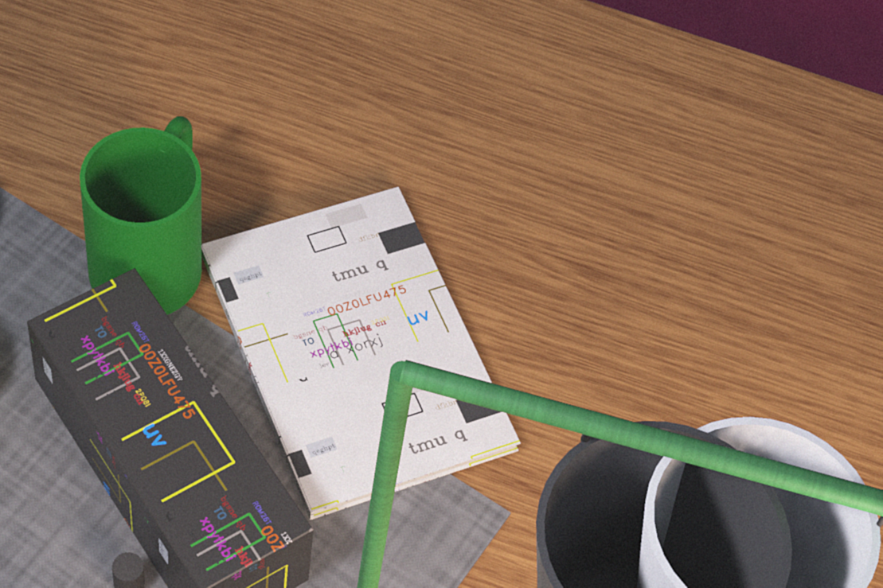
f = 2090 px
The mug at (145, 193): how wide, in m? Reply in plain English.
Something like 0.068 m.
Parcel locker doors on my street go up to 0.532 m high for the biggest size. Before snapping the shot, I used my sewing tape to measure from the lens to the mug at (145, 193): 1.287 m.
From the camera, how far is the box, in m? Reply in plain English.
Depth: 1.162 m.
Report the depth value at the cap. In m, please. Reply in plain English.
That's 1.17 m.
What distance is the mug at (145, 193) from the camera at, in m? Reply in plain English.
The depth is 1.287 m.
